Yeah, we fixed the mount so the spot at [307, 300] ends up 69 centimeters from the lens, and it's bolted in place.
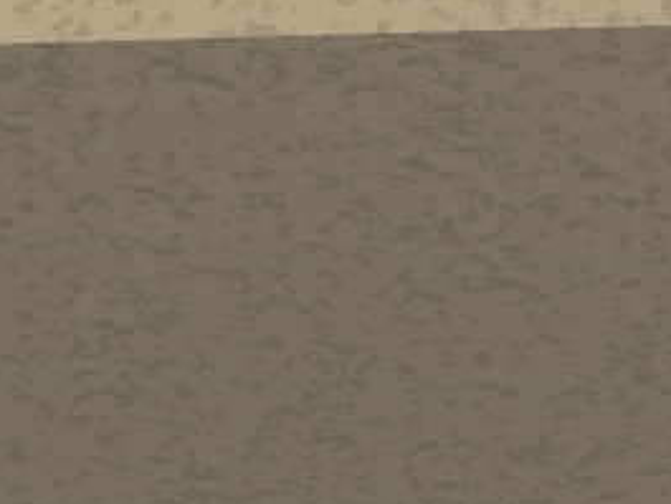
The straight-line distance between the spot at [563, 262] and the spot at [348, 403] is 5 centimeters.
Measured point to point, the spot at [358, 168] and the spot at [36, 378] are 7.4 centimeters apart.
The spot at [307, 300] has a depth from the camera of 69 centimeters.
